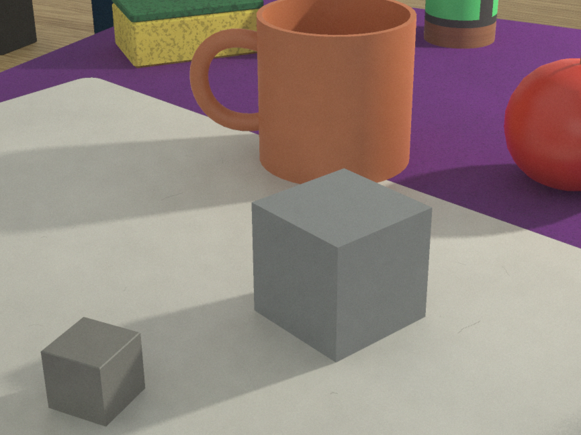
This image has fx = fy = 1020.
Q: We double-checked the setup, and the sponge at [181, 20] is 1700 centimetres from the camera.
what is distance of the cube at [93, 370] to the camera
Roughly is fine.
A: 34 centimetres
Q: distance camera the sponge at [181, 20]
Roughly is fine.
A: I think there's been a mix-up: it looks like 69 centimetres, not 1700 centimetres.
